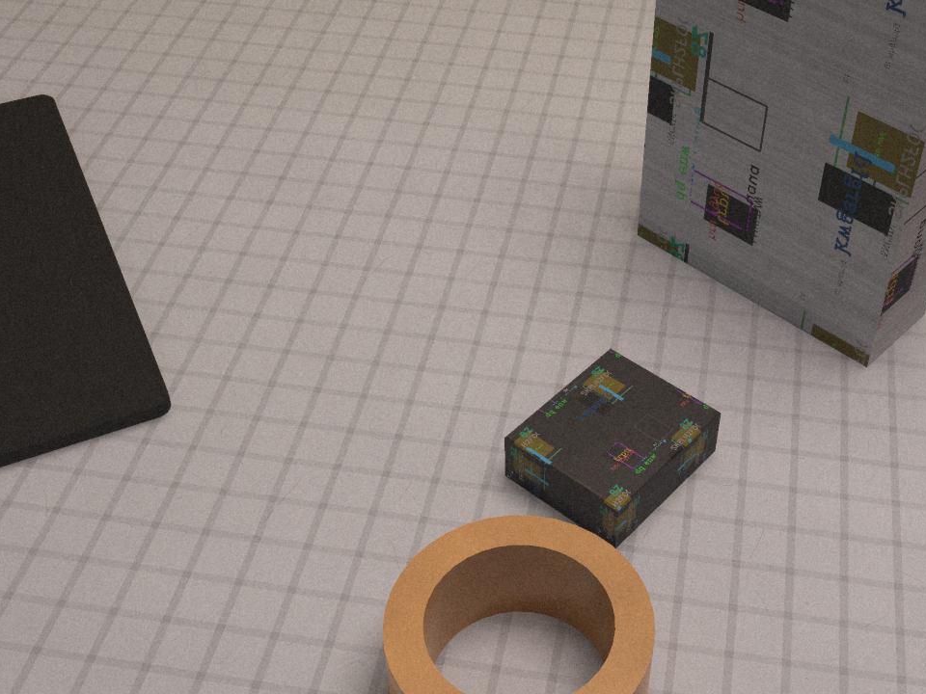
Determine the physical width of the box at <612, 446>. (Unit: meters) 0.084
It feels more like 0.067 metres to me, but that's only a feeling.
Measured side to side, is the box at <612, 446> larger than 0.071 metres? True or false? True.
